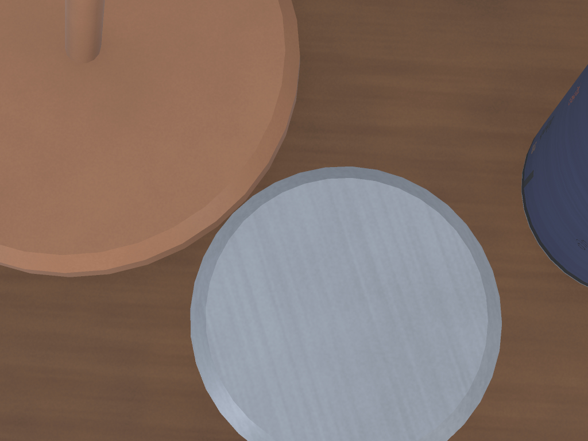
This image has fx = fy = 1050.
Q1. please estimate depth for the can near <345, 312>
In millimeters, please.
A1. Maybe 245 millimetres.

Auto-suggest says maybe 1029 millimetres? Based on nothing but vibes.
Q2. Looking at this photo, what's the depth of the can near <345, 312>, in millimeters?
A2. Roughly 245 millimetres from the viewpoint.

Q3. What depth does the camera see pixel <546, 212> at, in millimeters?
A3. Around 334 millimetres.

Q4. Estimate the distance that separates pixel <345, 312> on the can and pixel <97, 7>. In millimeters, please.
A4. It comes to 135 millimetres.

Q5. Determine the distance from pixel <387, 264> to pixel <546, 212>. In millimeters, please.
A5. That's roughly 105 millimetres.

